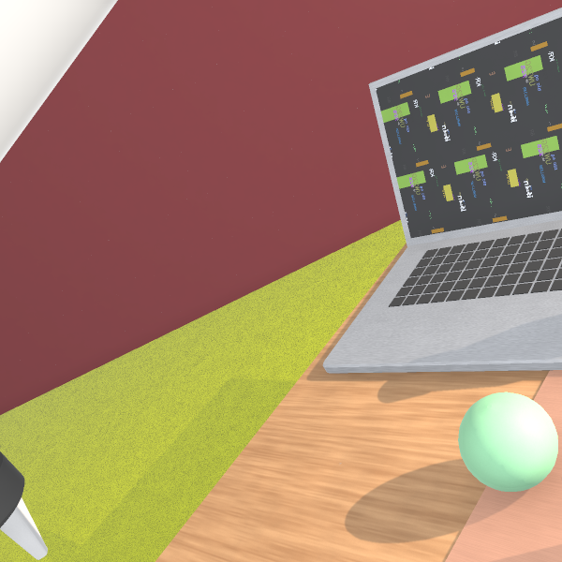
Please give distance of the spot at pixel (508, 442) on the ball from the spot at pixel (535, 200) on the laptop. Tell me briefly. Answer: About 37.8 centimetres apart.
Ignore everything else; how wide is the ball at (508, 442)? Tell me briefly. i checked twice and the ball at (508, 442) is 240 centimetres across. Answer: That 240 centimetres doesn't fit this picture. I'd estimate 6.4 centimetres.
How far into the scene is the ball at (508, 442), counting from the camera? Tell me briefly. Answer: Approximately 41.9 centimetres.
